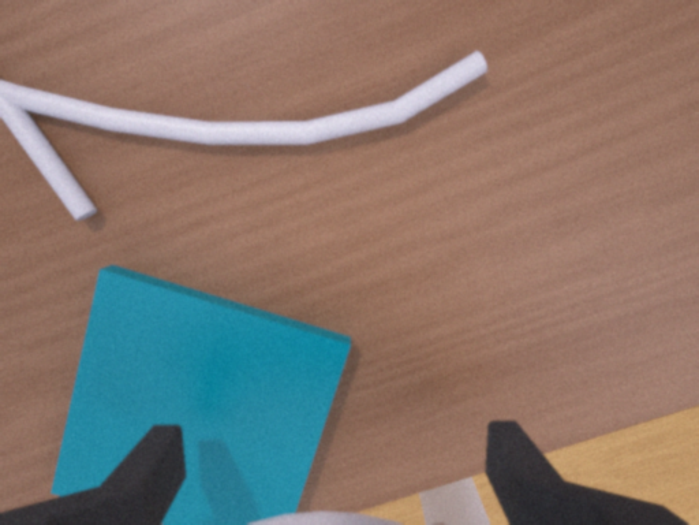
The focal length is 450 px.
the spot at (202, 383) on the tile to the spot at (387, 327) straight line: 59 mm
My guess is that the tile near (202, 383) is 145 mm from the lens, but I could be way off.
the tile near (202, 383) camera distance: 138 mm
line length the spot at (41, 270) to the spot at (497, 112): 145 mm
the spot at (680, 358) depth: 143 mm
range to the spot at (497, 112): 130 mm
